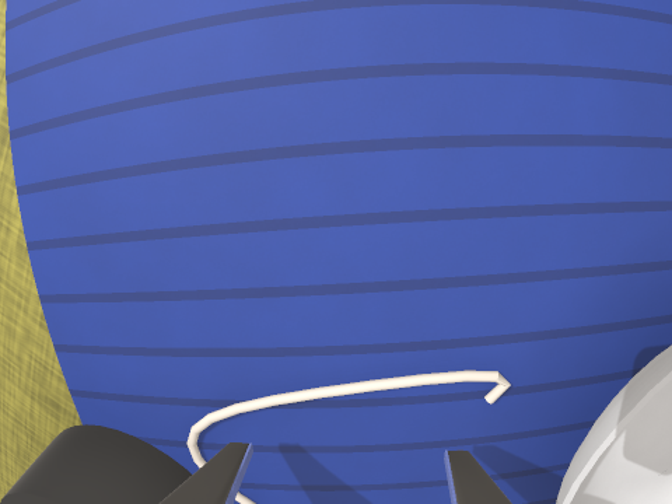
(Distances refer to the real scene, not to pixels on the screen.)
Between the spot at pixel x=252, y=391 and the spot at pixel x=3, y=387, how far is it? 0.14 m
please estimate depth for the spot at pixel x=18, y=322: 0.16 m
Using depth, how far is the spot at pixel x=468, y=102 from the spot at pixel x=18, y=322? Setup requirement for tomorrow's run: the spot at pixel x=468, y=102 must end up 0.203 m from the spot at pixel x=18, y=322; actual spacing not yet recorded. 0.197 m
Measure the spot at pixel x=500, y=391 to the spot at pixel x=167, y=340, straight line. 0.119 m
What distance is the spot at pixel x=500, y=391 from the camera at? 0.141 m
